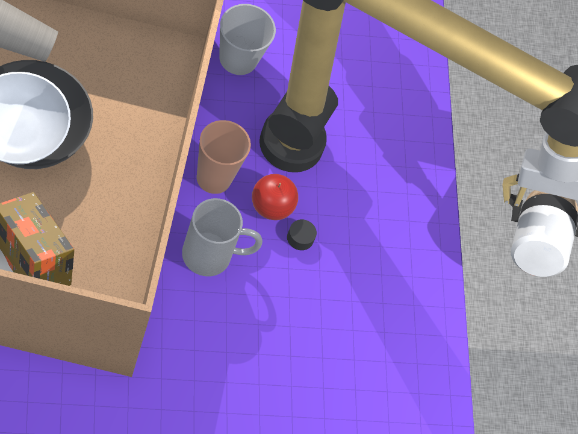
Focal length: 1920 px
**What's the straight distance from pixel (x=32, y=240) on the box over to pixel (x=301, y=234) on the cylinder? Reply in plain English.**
approx 0.44 m

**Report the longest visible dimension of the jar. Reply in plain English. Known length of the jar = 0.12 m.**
It's 0.12 m long.

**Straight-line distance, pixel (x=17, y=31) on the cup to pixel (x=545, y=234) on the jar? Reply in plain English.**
I get 0.83 m.

